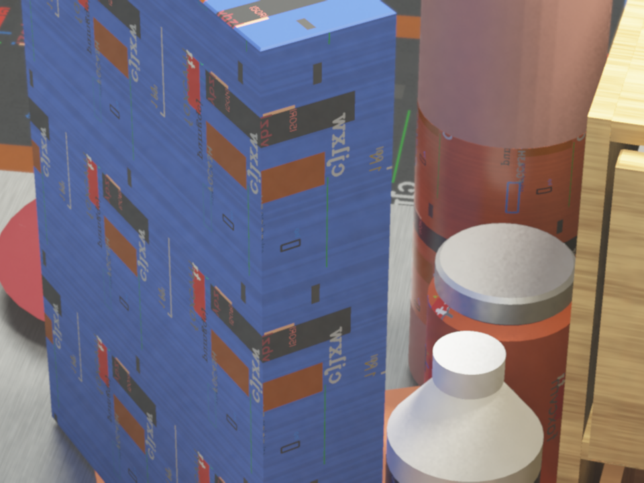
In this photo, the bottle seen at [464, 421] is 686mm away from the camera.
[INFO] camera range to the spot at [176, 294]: 682mm
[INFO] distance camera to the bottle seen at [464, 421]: 686mm
